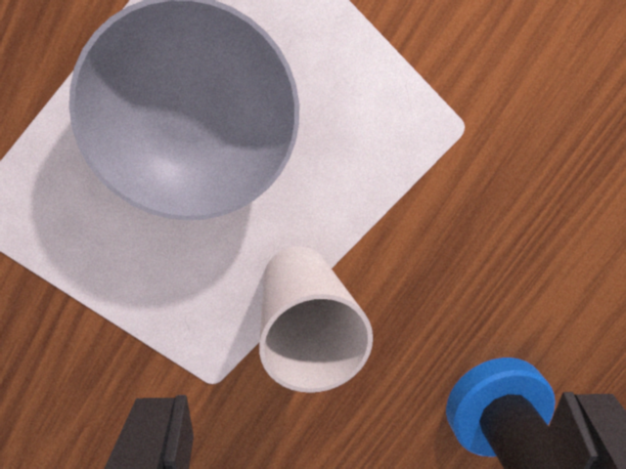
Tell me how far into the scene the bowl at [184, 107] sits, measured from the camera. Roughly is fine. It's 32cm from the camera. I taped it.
32cm

